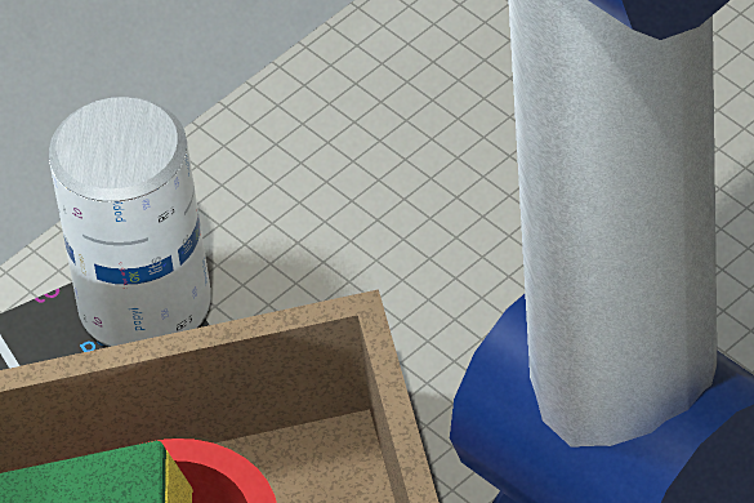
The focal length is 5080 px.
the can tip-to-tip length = 0.12m
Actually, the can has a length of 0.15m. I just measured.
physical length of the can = 0.15m
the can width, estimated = 0.08m
